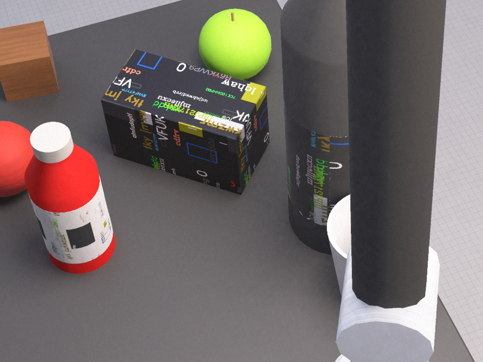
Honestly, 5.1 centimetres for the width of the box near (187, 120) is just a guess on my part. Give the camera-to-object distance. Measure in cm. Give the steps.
Actual size ~ 9.8 cm
Endpoints: (169, 172), (201, 68)
Size in pixels = sqrt((201 - 169)**2 + (172 - 68)**2) = 109 px
Focal length ~ 1150 px
Distance = focal length * actual size / size in pixels = 1150 * 9.8 / 109 = 103.4 cm
